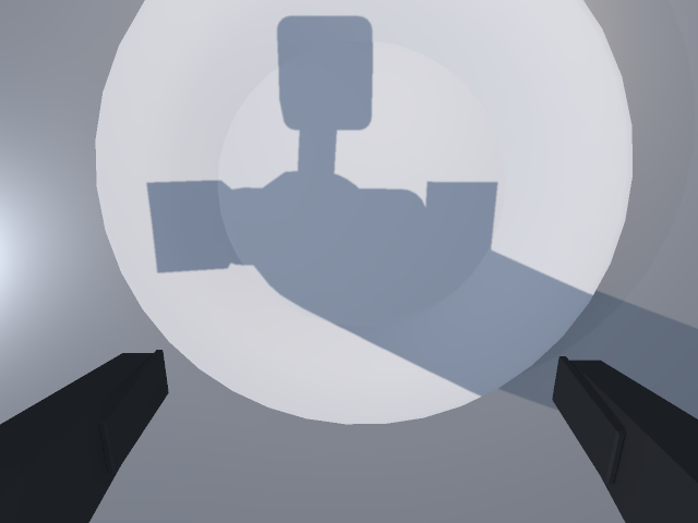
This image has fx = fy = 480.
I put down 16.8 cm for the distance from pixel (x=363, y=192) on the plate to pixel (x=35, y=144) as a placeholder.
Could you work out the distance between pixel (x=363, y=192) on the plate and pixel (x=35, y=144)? About 16.9 cm apart.
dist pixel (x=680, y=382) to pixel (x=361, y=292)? Roughly 19.4 cm.
